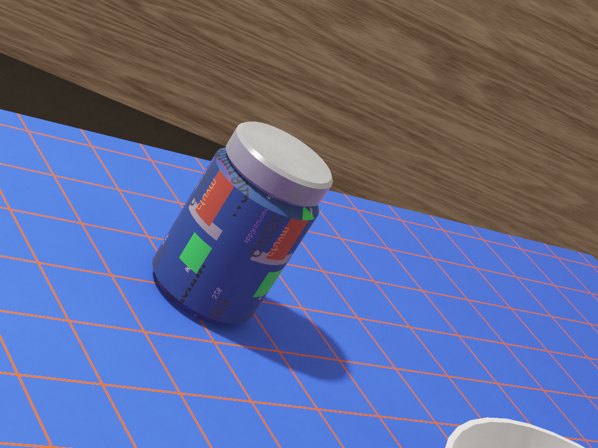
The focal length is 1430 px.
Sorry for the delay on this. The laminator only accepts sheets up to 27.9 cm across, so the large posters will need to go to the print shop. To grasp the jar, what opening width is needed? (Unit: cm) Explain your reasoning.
Distance from the camera ≈ 72.9 cm
Opposite edges: (191, 195), (291, 255)
Size in pixels = √((291 - 191)² + (255 - 195)²) = 117 px
Physical size = distance from the camera · size in pixels / focal length = 72.9 · 117 / 1430 = 6.0 cm
